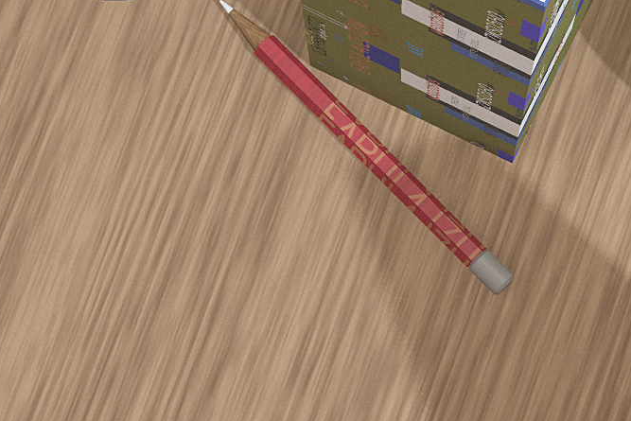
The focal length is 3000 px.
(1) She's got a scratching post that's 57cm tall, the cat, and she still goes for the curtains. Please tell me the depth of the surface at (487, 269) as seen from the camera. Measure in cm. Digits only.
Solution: 96
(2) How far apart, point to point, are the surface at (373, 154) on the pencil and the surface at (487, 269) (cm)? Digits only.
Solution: 5
